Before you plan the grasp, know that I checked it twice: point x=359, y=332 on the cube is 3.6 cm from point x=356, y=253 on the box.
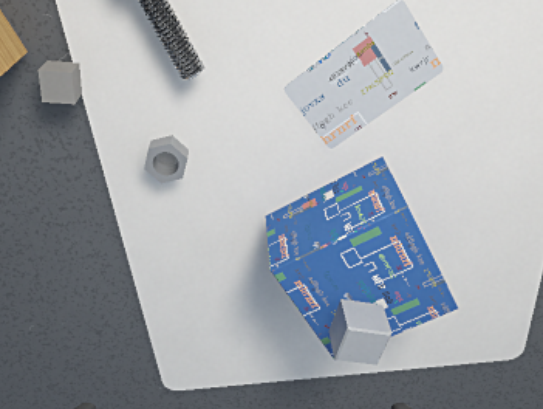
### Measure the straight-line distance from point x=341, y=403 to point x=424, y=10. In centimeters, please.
26.4

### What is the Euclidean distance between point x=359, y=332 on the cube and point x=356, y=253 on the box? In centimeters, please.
3.6

